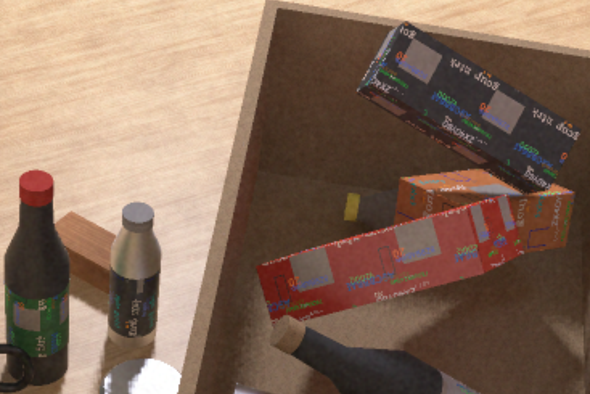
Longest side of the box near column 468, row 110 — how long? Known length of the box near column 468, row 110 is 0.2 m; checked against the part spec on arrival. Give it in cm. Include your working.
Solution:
Actual size = 20.0 cm (given)
Answer: 20.0 cm
